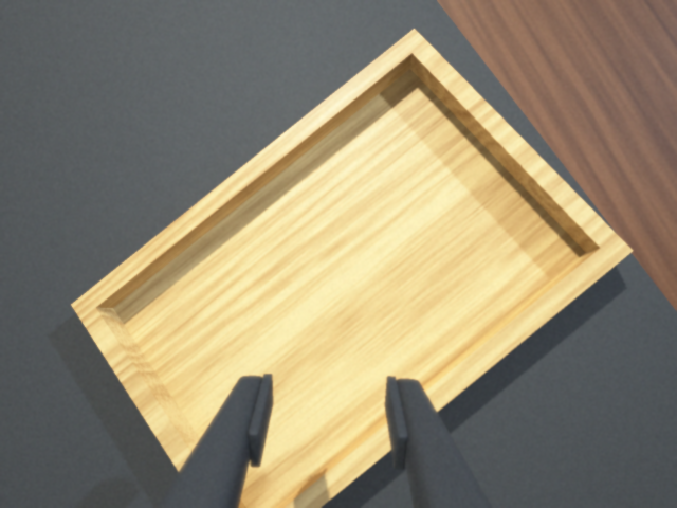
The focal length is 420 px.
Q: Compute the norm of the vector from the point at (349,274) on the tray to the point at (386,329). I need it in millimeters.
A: 25 millimeters
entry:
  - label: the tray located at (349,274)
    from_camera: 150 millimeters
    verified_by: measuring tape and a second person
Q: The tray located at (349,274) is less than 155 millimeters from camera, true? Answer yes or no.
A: yes
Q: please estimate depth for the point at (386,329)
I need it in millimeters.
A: 146 millimeters
